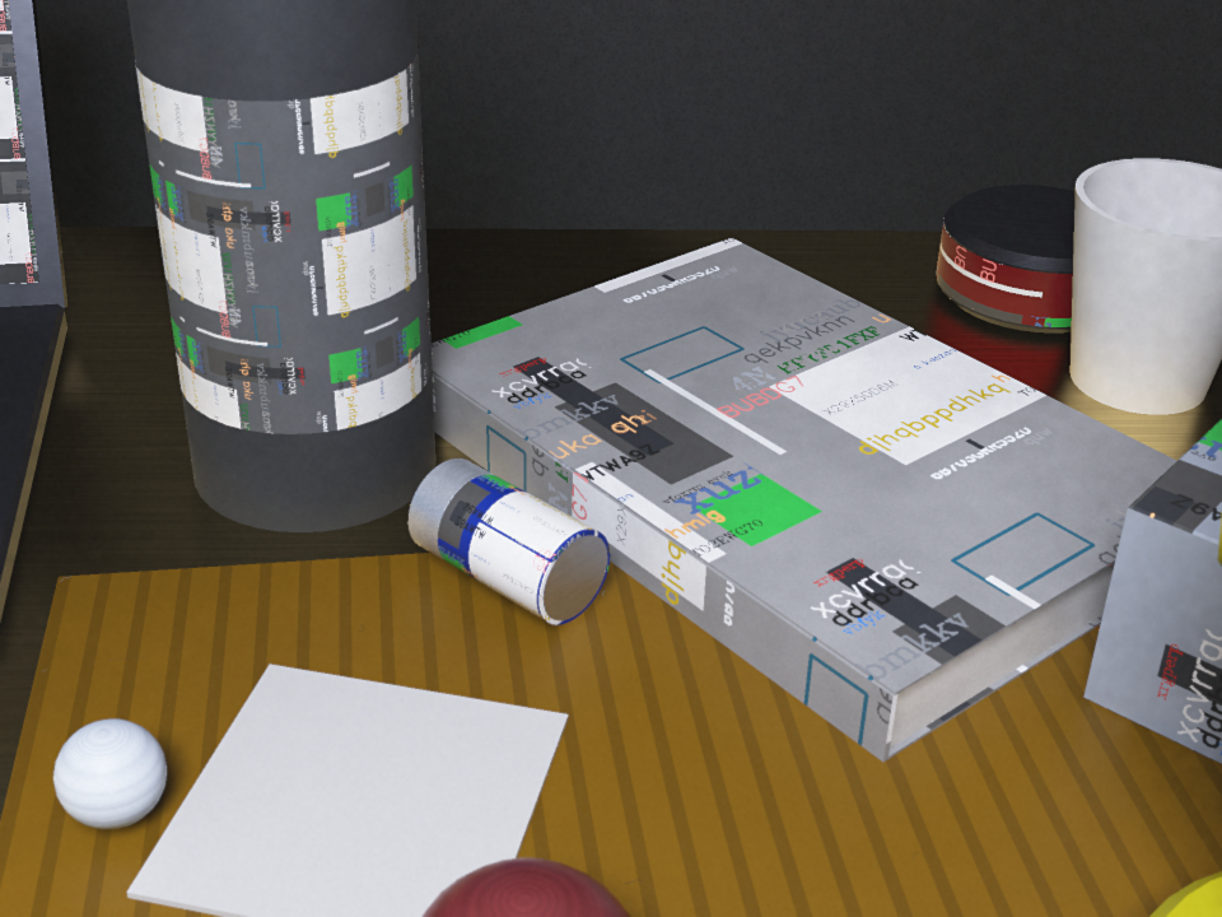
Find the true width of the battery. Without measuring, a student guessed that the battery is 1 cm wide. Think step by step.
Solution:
Distance: about 52.4 cm
Opposite edges: (484, 583), (532, 495)
Size in the image = sqrt((532 - 484)^2 + (583 - 495)^2) = 100 px
Focal length: about 1640 px
True size = distance * size in the image / focal length = 52.4 * 100 / 1640 = 3.2 cm
